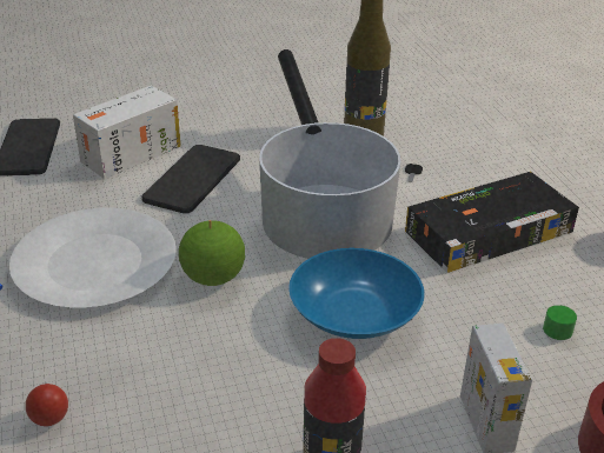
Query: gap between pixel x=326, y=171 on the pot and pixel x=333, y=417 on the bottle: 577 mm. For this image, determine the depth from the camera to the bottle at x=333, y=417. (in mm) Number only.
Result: 822
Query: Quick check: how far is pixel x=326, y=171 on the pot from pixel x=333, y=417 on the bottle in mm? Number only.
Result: 577
